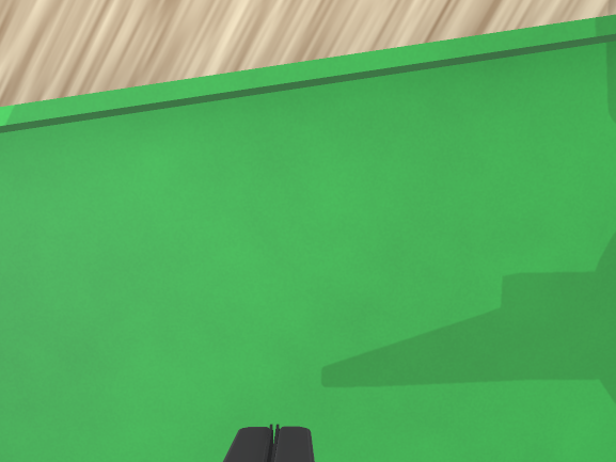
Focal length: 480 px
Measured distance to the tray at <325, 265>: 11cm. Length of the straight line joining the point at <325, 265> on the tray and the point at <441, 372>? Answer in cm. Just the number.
3.8

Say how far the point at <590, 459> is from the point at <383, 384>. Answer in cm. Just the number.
5.4

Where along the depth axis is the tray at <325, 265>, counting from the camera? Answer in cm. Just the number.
11

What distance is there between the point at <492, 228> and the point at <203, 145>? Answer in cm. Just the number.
6.8

